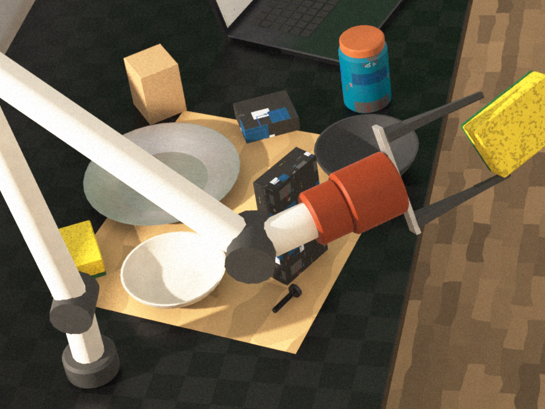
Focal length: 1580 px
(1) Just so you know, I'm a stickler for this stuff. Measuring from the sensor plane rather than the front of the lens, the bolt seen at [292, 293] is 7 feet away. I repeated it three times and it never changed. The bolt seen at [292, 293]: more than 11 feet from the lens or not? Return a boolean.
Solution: false
